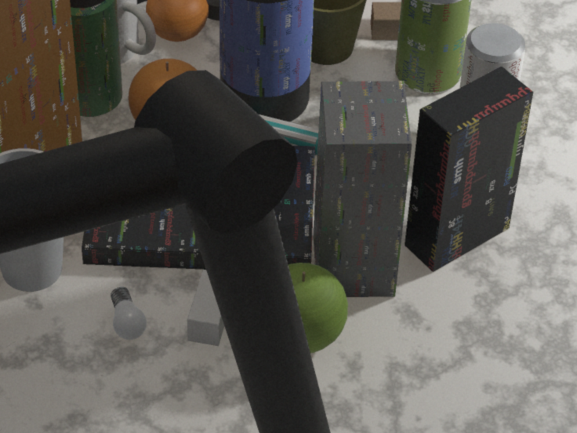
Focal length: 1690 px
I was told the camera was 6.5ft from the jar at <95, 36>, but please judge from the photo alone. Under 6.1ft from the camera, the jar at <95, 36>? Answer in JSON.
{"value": true}
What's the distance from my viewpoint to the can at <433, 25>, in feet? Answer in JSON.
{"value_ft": 5.3}
